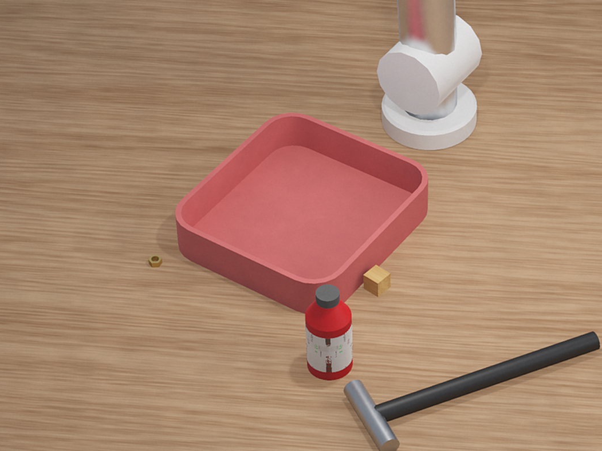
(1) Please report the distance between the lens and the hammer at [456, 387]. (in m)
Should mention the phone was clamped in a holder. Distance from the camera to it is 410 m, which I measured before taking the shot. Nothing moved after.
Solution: Roughly 2.8 m. The 410 m figure must have the wrong number or unit.
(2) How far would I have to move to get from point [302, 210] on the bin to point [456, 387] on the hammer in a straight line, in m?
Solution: 0.41 m
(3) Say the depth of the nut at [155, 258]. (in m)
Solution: 3.02 m
